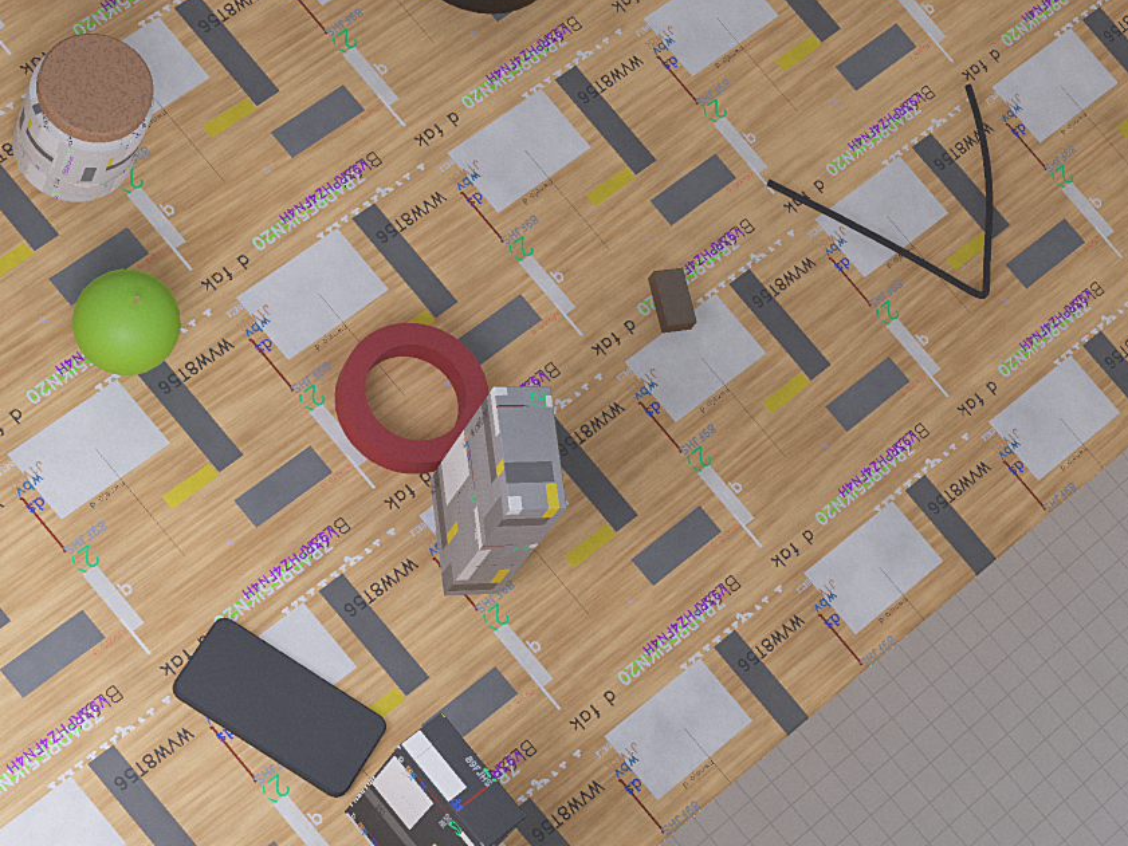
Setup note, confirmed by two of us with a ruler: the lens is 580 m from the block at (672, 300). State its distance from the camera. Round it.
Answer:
580 m can't be right. It looks like about 2.8 m.
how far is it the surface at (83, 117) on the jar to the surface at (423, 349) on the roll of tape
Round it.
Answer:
0.3 m
